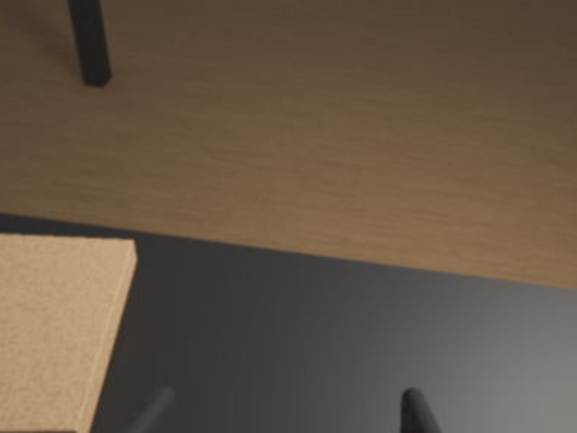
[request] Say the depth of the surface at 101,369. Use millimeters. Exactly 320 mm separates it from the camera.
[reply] 320 mm.
